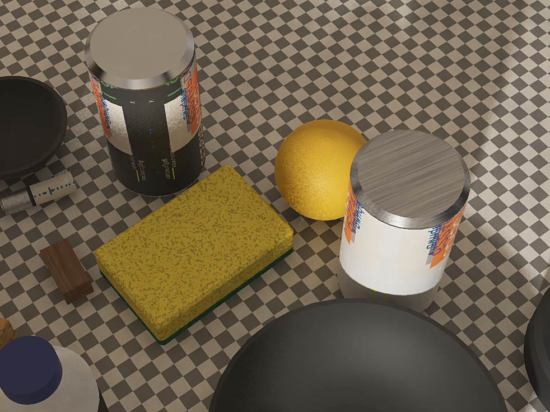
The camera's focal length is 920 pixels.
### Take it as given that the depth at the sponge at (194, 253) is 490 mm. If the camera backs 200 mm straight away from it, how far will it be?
690 mm

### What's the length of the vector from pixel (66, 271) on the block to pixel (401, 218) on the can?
190 mm

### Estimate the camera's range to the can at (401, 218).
409 mm

